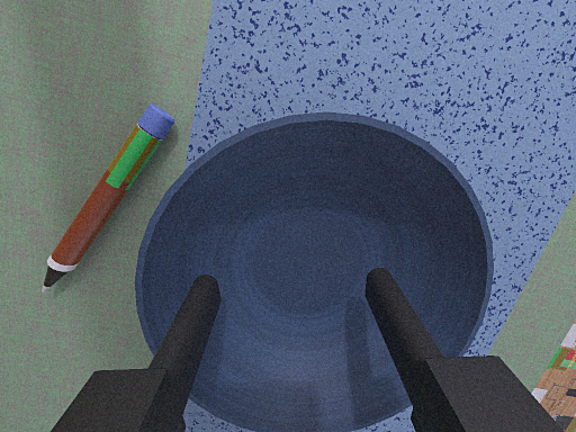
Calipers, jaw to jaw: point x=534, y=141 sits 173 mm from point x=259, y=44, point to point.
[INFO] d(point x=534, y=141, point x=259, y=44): 173 mm
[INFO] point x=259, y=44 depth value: 131 mm
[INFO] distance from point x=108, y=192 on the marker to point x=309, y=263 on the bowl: 120 mm
